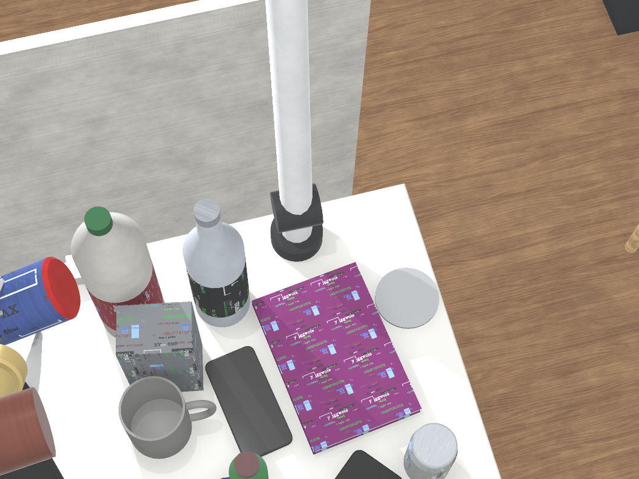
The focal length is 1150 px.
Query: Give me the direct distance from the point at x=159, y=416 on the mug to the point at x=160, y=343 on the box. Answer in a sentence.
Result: The straight-line distance between the point at x=159, y=416 on the mug and the point at x=160, y=343 on the box is 0.17 m.
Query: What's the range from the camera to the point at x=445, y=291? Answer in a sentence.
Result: Seen from the camera, the point at x=445, y=291 lies at a depth of 2.62 m.
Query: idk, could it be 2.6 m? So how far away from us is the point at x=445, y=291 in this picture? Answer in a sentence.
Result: The point at x=445, y=291 sits 2.62 m from the camera.
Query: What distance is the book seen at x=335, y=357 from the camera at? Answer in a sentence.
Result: Seen from the camera, the book seen at x=335, y=357 lies at a depth of 1.55 m.
